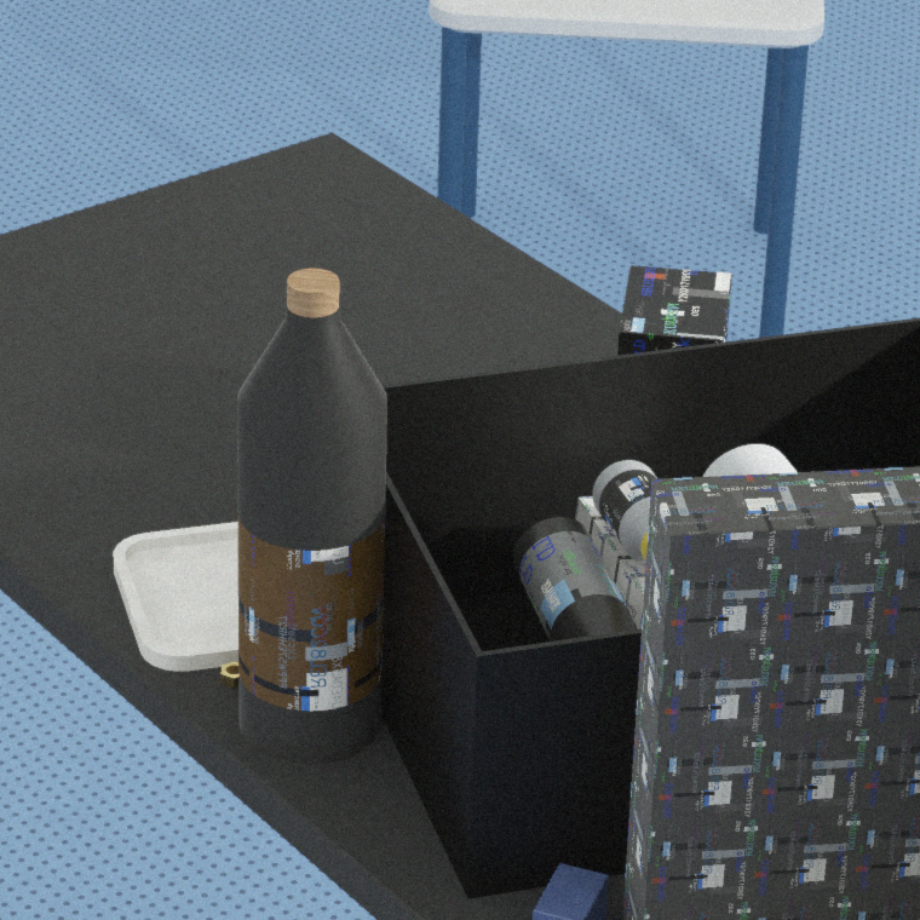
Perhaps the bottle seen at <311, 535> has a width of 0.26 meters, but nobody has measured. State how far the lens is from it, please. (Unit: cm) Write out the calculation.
True size ≈ 8.6 cm
Edges: (237, 516), (384, 516)
Size in the image = 384 - 237 = 147 px
Focal length ≈ 3490 px
Distance = focal length * true size / size in the image = 3490 * 8.6 / 147 = 204.2 cm
